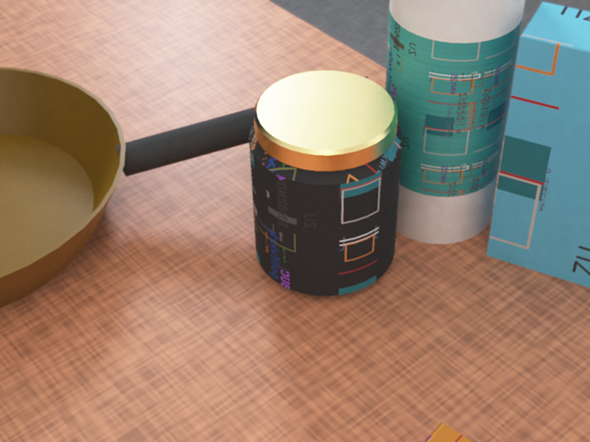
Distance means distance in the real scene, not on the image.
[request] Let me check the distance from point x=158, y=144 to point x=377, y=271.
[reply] Roughly 16.7 centimetres
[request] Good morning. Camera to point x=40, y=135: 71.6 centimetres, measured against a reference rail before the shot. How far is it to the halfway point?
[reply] 35.8 centimetres
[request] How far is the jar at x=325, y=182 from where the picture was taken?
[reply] Roughly 53.2 centimetres
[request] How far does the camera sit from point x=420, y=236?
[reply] Roughly 63 centimetres
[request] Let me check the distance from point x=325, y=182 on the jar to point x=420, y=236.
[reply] Roughly 12.1 centimetres
